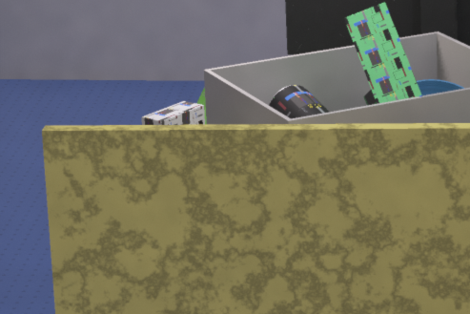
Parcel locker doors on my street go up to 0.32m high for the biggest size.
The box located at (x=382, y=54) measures 0.06m across.
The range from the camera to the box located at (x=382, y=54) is 3.29m.
